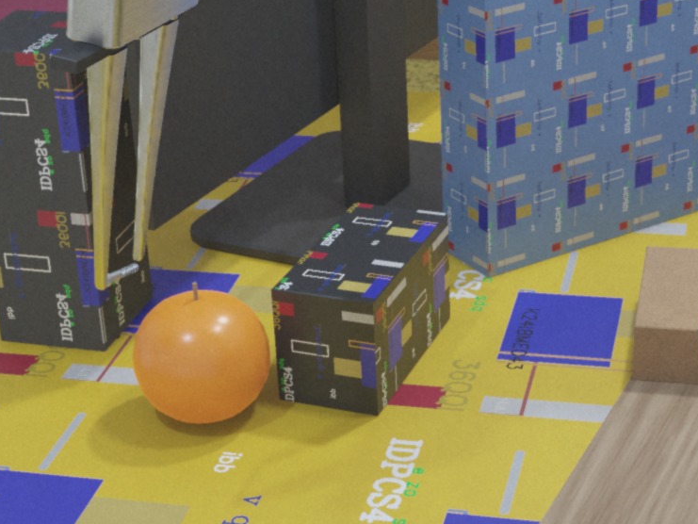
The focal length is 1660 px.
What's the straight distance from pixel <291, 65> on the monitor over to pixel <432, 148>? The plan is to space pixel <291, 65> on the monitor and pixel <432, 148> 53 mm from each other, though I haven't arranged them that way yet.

Measured in 3D, the distance from pixel <291, 65> on the monitor to pixel <432, 148> is 221 mm.

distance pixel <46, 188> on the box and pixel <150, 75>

In the real scene, pixel <46, 188> on the box and pixel <150, 75> are separated by 255 mm, point to point.

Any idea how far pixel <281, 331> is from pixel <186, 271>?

The segment joining pixel <281, 331> and pixel <186, 271> has a length of 200 mm.

